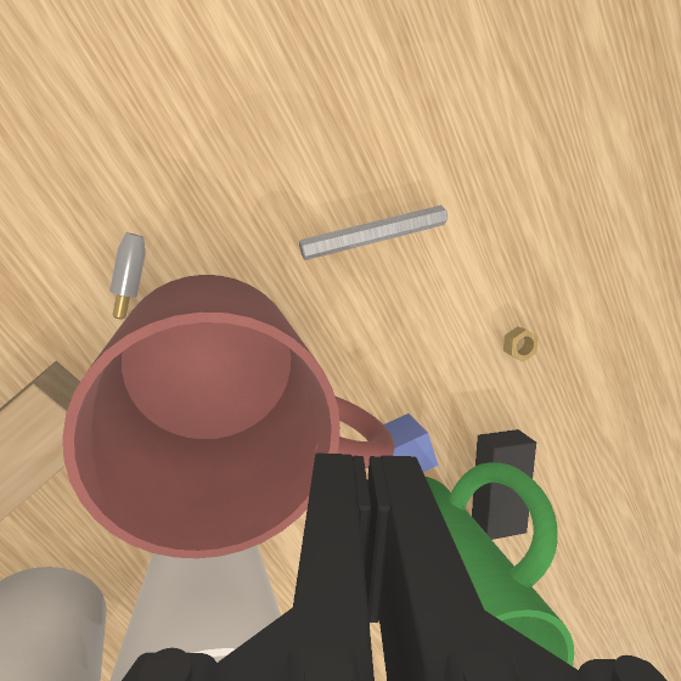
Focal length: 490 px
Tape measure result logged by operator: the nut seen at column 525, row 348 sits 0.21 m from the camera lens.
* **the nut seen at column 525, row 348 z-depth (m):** 0.21
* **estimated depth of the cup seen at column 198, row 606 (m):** 0.136
